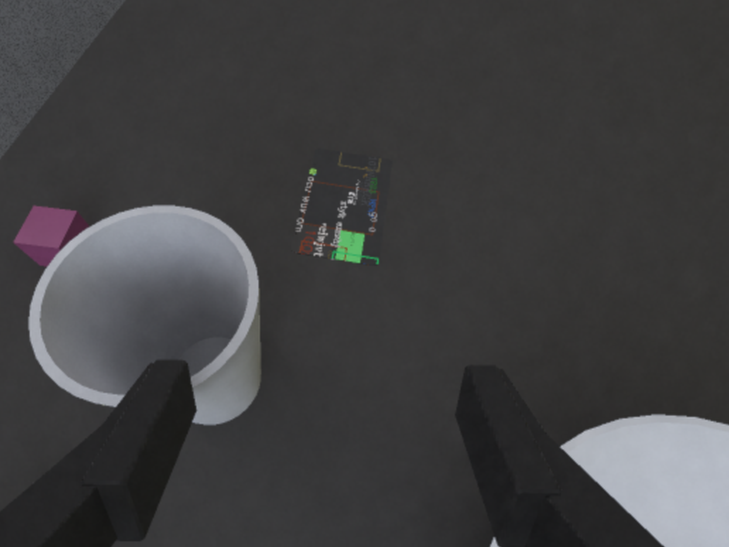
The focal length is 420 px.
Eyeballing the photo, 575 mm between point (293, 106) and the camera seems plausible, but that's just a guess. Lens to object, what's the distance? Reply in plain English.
About 309 mm.
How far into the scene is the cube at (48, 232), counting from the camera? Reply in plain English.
The cube at (48, 232) sits about 209 mm away.
